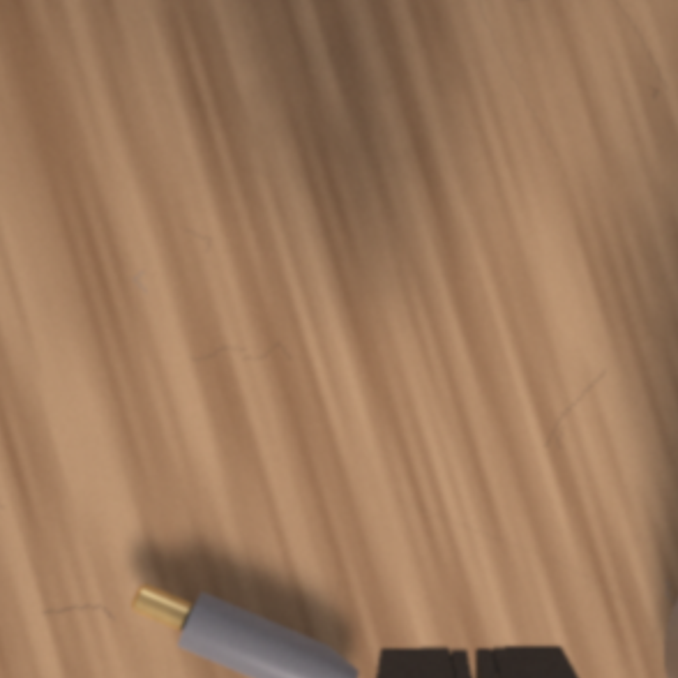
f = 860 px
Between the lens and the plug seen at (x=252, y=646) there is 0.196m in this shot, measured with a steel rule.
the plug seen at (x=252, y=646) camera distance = 0.196m.
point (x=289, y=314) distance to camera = 0.217m.
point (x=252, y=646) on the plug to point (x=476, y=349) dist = 0.09m.
